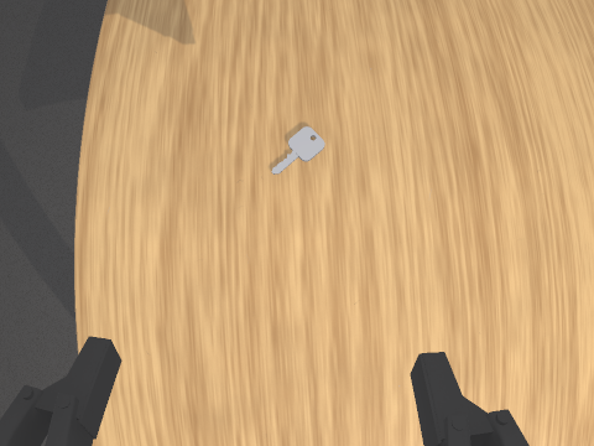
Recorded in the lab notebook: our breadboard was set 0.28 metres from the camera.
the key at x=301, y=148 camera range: 0.26 metres
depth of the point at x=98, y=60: 0.276 metres
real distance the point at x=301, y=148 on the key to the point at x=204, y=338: 0.143 metres
